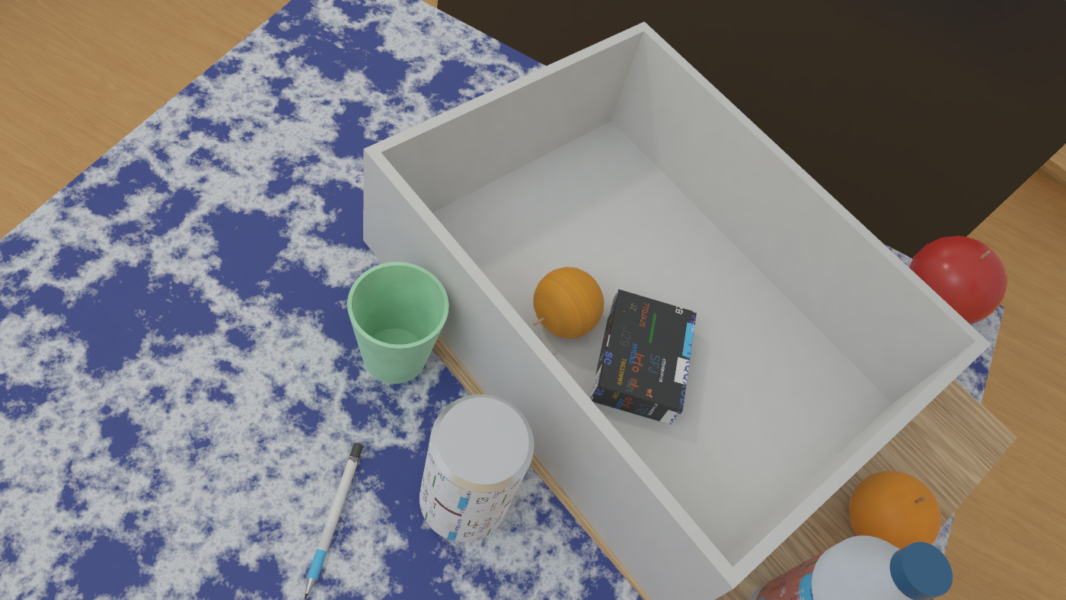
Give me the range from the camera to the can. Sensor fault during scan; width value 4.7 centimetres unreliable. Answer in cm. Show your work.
True span ~ 6.2 cm
Endpoints: (428, 446), (517, 490)
Apparent span = sqrt((517 - 428)**2 + (490 - 446)**2) = 99 px
Focal length ~ 830 px
Depth = focal length * true span / apparent span = 830 * 6.2 / 99 = 52.0 cm
